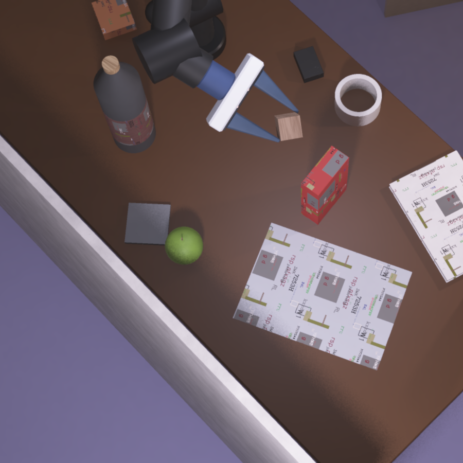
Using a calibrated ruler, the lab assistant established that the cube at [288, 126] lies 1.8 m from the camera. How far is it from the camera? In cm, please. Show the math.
Depth = 180.0 cm (as stated)
No estimate is needed, so the answer is 180.0 cm.
